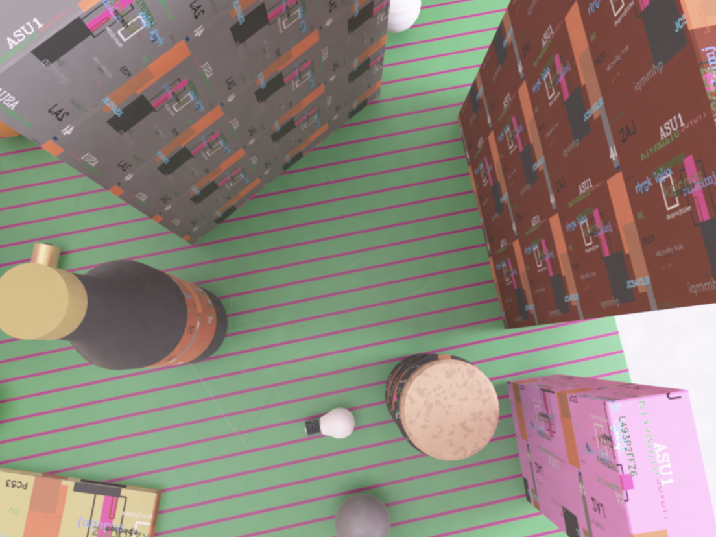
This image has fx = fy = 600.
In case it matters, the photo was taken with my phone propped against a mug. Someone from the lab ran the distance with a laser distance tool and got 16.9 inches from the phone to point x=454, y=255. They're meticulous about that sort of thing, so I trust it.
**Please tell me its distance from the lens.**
16.9 inches

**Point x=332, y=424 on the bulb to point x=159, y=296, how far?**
6.3 inches

